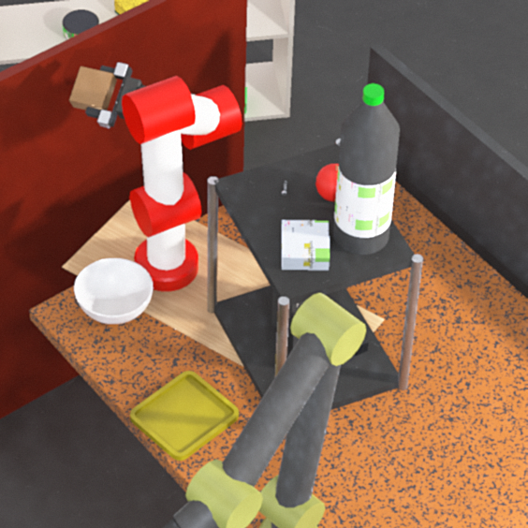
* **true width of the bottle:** 0.09 m
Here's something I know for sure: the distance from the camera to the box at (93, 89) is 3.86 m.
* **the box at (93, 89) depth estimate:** 3.86 m
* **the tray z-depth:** 3.63 m
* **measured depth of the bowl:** 3.82 m
